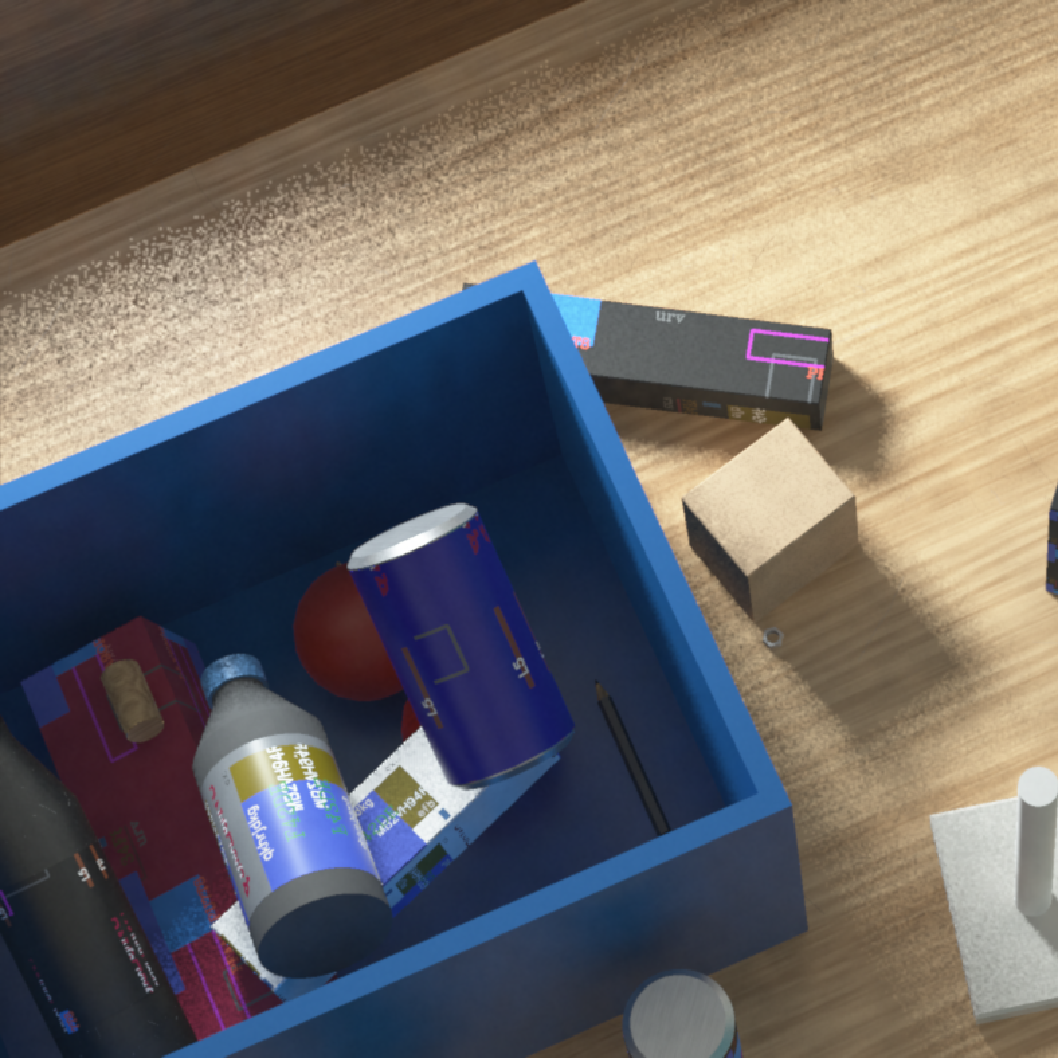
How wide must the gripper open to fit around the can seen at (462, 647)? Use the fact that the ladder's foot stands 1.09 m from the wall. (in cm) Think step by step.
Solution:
Depth ≈ 206.2 cm
Opposite edges: (399, 677), (526, 619)
Span in the image = sqrt((526 - 399)^2 + (677 - 619)^2) = 140 px
Focal length ≈ 4420 px
Real span = depth * span in the image / focal length = 206.2 * 140 / 4420 = 6.5 cm
